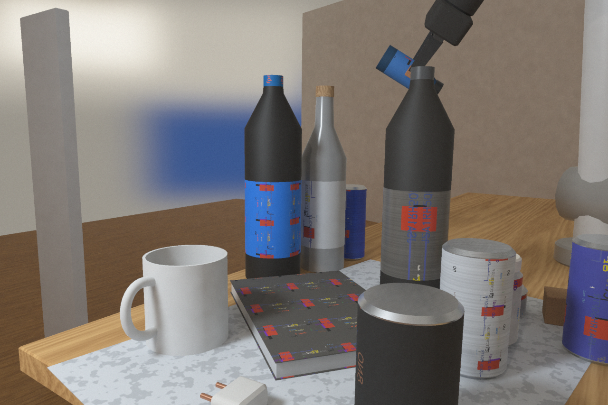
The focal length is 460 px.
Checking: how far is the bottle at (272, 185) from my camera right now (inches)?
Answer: 26.3
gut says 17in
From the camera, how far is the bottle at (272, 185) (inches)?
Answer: 26.3
